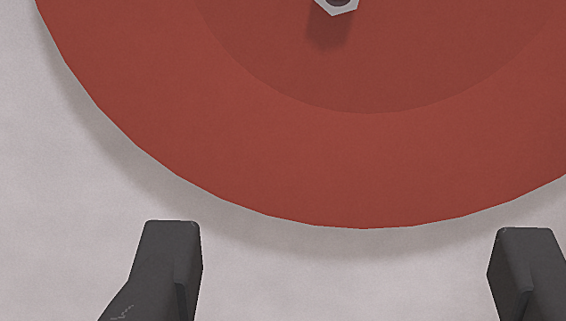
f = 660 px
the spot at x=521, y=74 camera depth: 258 millimeters
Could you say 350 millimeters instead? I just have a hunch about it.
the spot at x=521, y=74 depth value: 258 millimeters
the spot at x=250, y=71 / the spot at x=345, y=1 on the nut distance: 49 millimeters
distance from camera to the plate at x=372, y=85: 265 millimeters
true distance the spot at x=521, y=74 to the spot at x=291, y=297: 162 millimeters
